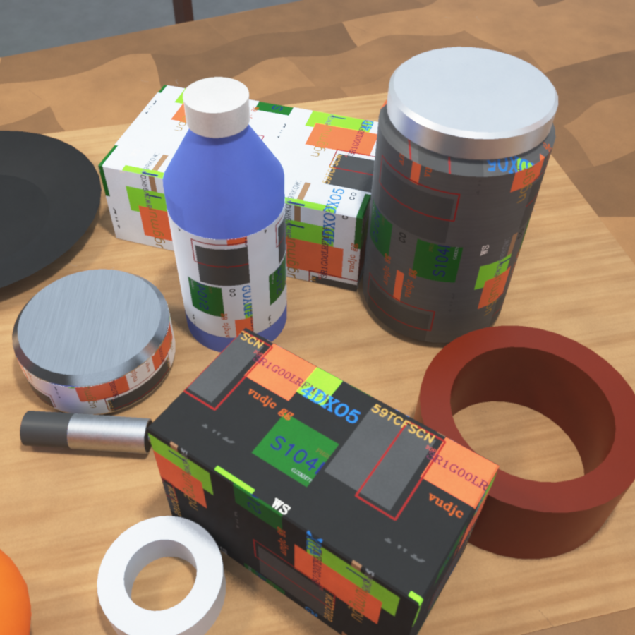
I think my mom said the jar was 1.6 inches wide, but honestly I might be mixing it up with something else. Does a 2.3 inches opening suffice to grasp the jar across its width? no
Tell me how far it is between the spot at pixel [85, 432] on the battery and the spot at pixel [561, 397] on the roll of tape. The 3D distance between the spot at pixel [85, 432] on the battery and the spot at pixel [561, 397] on the roll of tape comes to 9.7 inches.
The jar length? The overall length of the jar works out to 6.3 inches.
